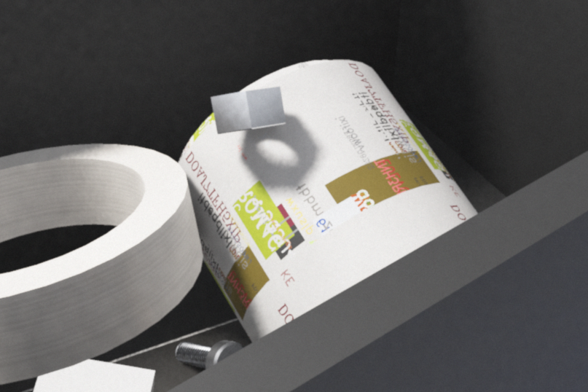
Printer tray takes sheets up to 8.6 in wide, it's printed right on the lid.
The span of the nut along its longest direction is 0.7 in.
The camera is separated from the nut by 8.8 in.
